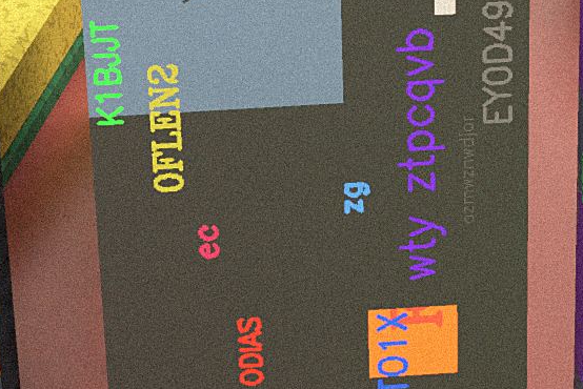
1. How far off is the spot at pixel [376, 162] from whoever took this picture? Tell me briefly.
Close to 0.461 m.
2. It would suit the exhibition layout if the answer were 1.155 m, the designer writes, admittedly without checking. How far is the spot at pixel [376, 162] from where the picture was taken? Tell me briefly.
Maybe 0.461 m.
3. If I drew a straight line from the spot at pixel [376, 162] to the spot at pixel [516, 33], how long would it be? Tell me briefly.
Looks like 0.027 m.
